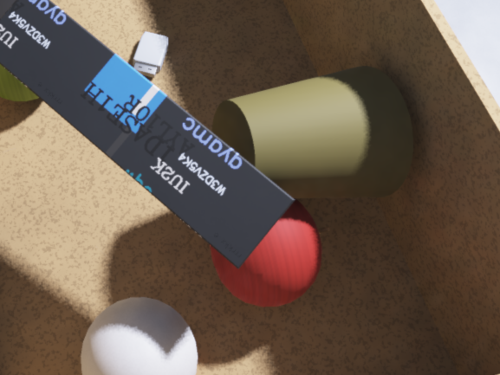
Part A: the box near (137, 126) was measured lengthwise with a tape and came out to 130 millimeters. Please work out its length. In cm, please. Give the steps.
Real size = 13.0 cm (from the question)
No estimate is needed, so the answer is 13.0 cm.
